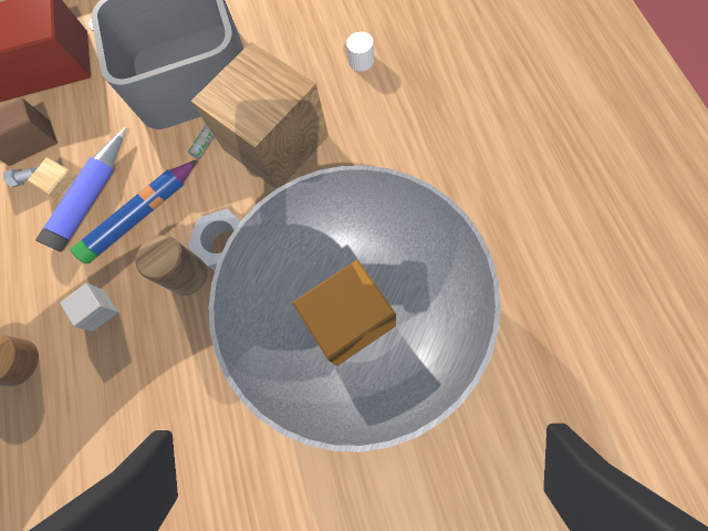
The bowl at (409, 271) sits 311 millimeters from the camera.
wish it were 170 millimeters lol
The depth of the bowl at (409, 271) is 311 millimeters.
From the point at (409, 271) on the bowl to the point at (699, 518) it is 221 millimeters.
